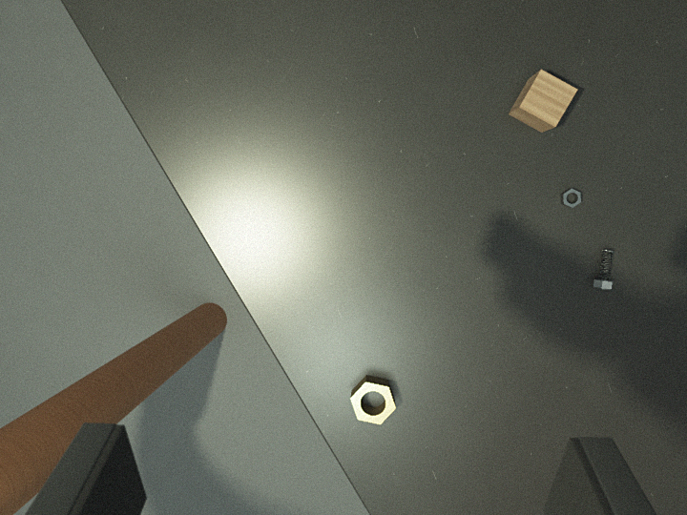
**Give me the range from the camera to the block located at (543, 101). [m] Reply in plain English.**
About 0.351 metres from the camera.

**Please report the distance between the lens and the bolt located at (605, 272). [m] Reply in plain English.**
That's 0.383 metres.

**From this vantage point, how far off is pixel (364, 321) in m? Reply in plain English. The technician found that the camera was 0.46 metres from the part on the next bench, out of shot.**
0.409 metres.

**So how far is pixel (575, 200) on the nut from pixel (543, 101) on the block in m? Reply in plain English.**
Looks like 0.083 metres.

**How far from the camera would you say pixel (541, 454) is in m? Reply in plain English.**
It's 0.412 metres away.

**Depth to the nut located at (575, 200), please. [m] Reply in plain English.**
0.382 metres, roughly.

